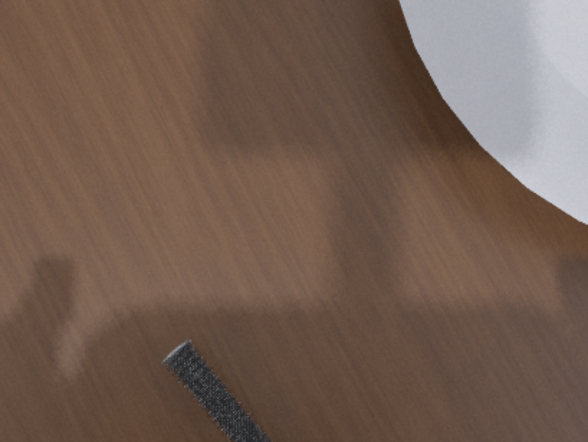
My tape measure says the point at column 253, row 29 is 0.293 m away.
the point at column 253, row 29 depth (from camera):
0.293 m
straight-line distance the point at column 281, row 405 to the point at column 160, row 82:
0.107 m
